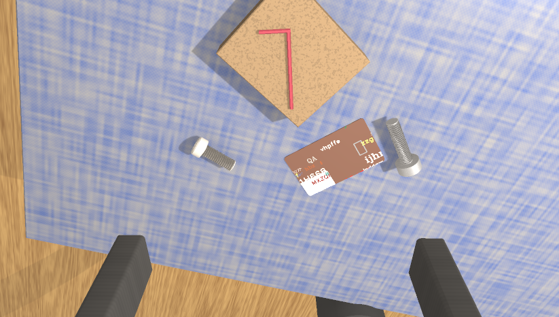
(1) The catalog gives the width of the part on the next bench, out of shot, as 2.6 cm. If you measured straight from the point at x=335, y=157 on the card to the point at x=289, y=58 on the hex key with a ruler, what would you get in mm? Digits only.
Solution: 120
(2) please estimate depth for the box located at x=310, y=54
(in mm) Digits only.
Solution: 311
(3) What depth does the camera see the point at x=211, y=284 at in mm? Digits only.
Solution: 1685
